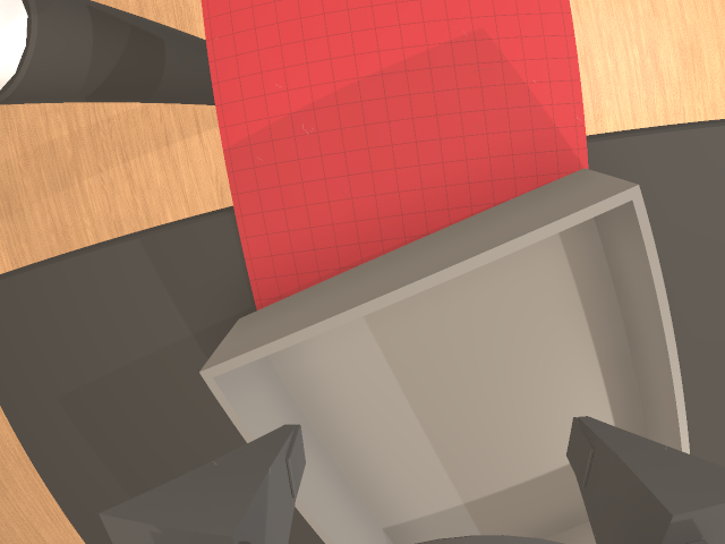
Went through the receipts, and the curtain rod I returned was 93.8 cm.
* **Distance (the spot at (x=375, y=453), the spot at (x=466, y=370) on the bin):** 9 cm
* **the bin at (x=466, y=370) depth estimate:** 29.3 cm
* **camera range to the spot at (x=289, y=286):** 28.7 cm
